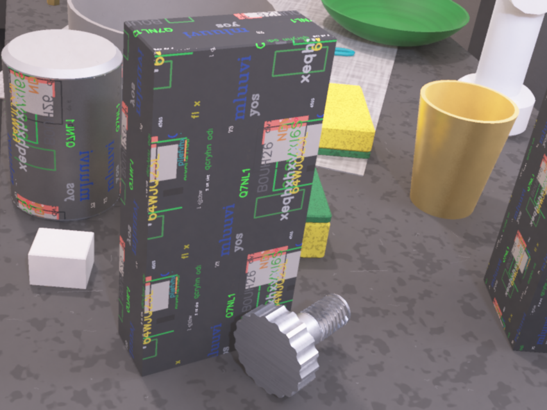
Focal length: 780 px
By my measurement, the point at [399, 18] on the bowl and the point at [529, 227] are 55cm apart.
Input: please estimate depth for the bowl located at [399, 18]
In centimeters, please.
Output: About 95.3 cm
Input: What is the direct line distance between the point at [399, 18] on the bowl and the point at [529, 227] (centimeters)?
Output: 55 cm
